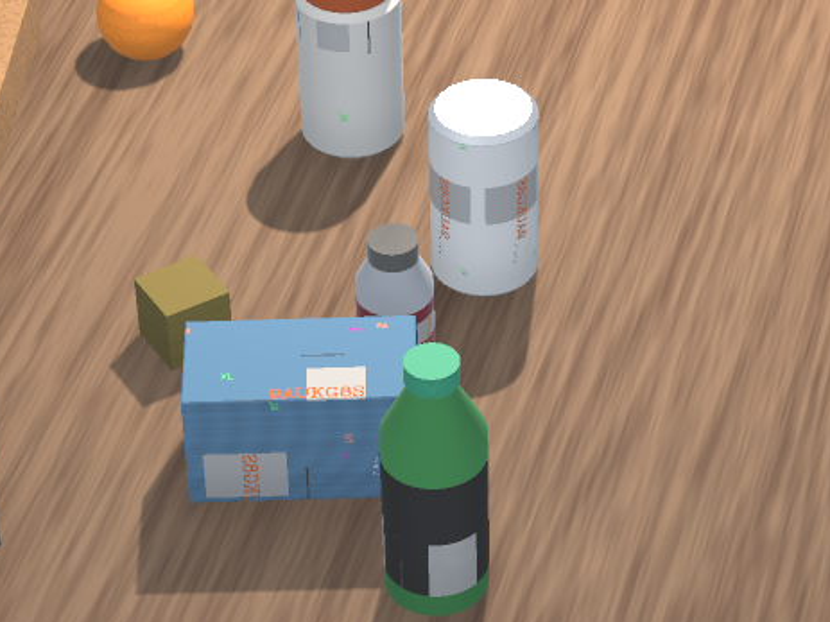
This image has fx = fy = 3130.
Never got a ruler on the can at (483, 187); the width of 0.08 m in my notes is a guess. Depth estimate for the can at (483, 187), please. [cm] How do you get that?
Actual size ≈ 6.3 cm
Edge pixels: (431, 187), (536, 187)
Size in the image = 536 - 431 = 105 px
Distance from the camera = focal length · actual size / size in the image = 3130 · 6.3 / 105 = 187.8 cm
